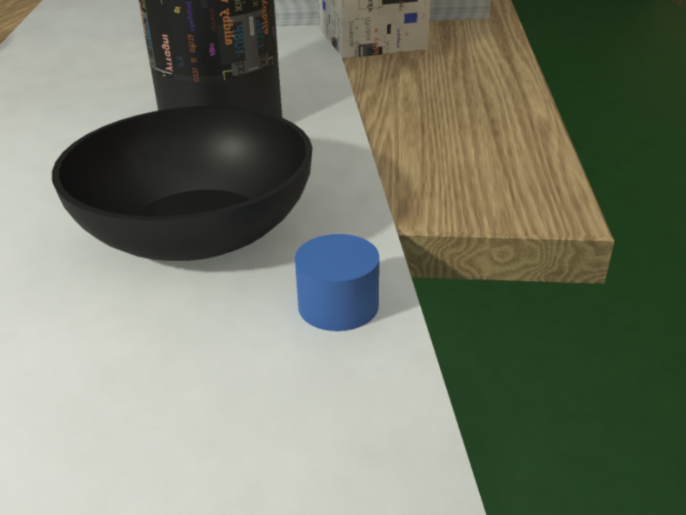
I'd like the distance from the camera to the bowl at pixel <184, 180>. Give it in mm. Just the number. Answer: 366
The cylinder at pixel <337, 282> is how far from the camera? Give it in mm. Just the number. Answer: 263
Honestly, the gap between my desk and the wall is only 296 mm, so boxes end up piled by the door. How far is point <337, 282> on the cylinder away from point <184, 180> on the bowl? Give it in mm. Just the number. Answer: 139
